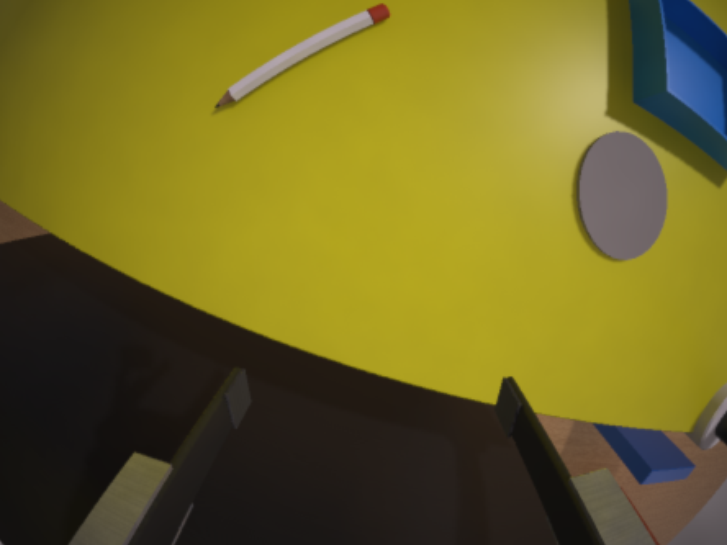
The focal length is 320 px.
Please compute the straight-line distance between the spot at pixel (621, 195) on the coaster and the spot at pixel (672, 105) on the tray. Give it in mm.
78
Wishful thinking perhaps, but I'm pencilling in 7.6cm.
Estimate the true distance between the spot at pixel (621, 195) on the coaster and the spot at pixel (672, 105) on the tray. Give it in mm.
78
